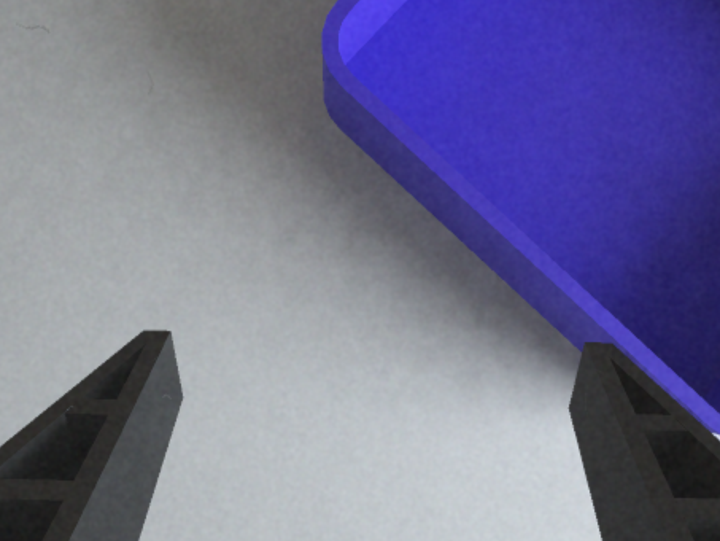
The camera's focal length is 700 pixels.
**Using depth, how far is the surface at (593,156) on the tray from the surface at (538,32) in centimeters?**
4.2 centimetres

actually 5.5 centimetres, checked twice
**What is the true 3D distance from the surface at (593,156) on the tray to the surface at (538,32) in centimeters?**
5.5 centimetres

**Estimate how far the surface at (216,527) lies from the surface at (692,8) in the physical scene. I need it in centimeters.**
28.1 centimetres

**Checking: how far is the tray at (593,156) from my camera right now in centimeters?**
27.9 centimetres

